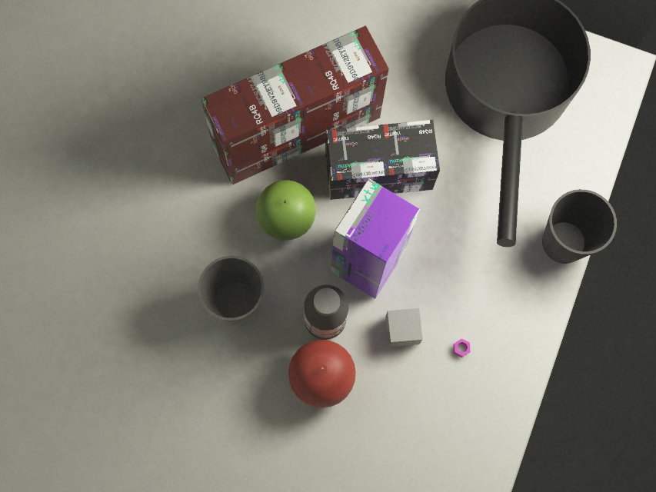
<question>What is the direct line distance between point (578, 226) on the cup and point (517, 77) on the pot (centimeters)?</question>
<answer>Around 21 centimeters</answer>
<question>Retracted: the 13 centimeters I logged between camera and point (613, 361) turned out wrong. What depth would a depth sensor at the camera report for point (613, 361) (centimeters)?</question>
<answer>Around 205 centimeters</answer>
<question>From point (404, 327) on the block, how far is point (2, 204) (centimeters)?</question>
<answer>Around 53 centimeters</answer>
